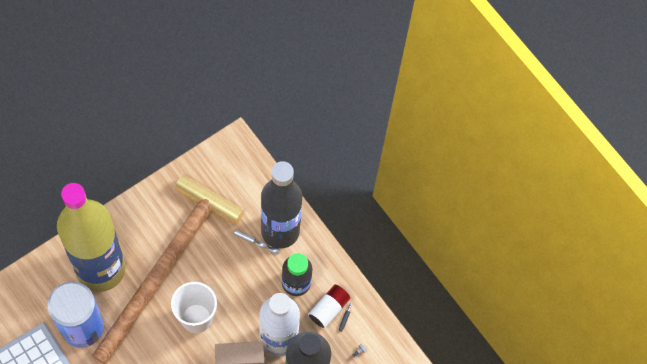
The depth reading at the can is 1.83 m.
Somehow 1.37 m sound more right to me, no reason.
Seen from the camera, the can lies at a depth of 1.83 m.
